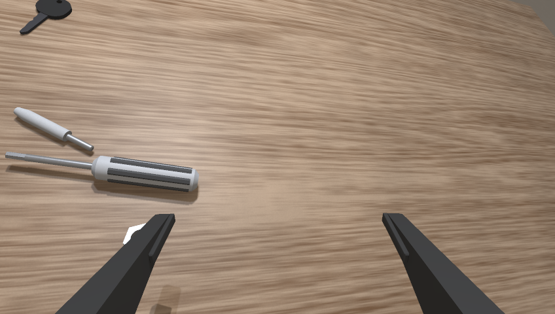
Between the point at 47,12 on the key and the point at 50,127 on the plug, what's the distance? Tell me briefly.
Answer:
Around 114 mm.
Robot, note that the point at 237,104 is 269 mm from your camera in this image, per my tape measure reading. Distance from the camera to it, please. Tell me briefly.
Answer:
That's 269 mm.
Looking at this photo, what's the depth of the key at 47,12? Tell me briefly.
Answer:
The depth is 253 mm.
